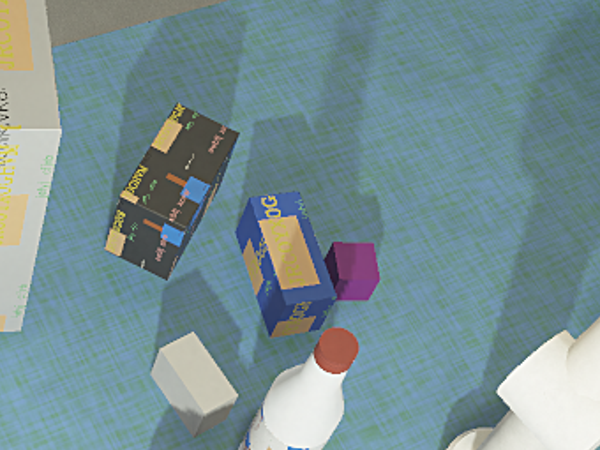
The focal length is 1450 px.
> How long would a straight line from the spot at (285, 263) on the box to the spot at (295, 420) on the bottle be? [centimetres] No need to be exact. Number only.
21
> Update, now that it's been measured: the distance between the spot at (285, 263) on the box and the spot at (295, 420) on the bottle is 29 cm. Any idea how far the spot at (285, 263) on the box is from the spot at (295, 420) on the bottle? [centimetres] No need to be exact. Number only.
29
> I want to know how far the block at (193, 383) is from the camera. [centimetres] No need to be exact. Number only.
167
